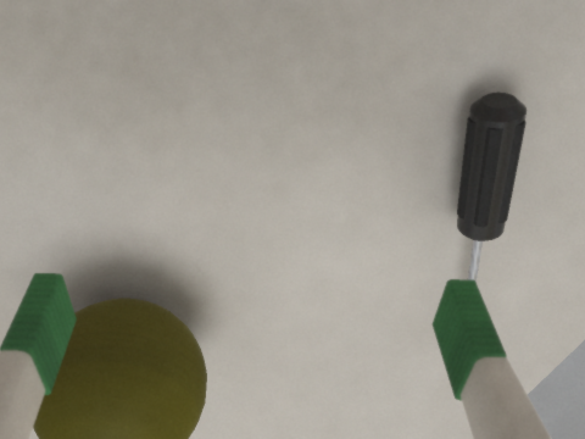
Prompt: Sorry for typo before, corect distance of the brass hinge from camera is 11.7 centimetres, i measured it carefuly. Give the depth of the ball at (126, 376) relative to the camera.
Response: Approximately 17.4 centimetres.

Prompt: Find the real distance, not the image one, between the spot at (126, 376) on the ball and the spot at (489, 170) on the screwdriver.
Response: Approximately 13.5 centimetres.

